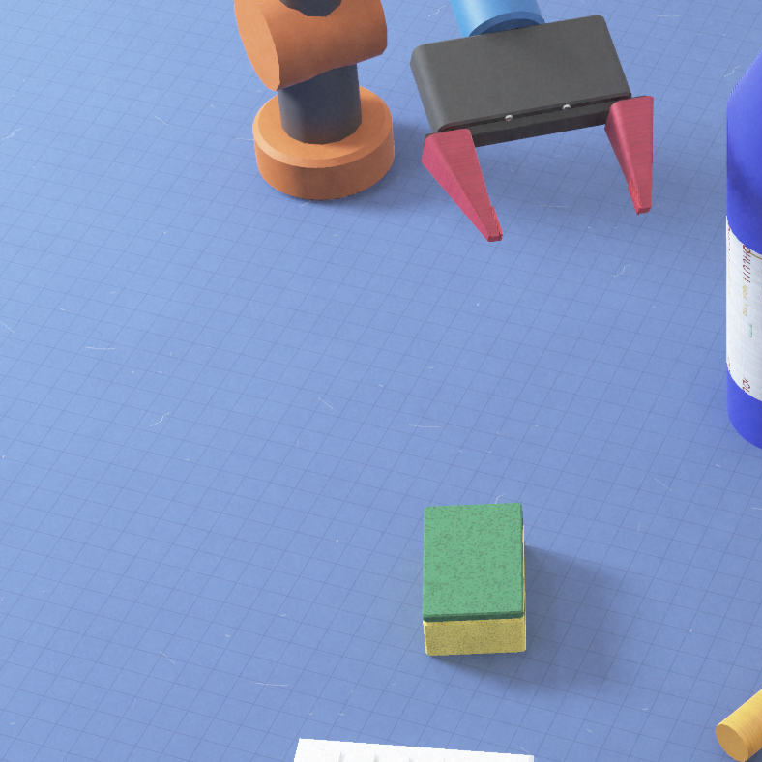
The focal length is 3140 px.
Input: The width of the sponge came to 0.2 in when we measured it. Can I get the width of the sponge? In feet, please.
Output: About 0.2 ft, going by the photo. Is 0.2 in a typo?
